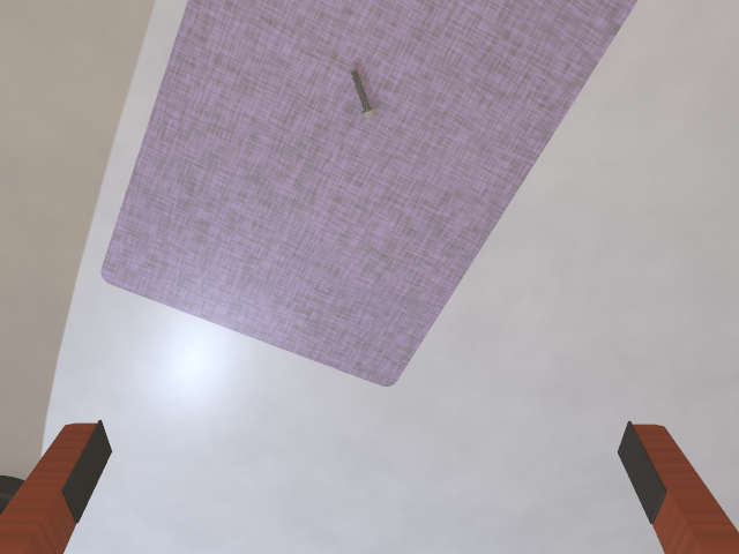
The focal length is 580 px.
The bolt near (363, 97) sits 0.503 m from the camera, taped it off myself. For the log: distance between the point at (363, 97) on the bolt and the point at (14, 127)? 0.311 m
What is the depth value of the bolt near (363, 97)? 0.503 m
